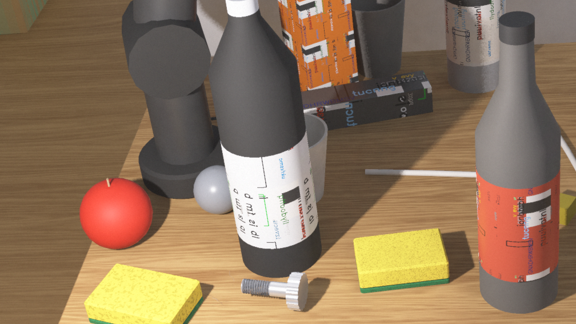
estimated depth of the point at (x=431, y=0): 165 cm
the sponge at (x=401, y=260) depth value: 111 cm
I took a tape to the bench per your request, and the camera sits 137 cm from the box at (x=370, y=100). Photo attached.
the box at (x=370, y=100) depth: 137 cm
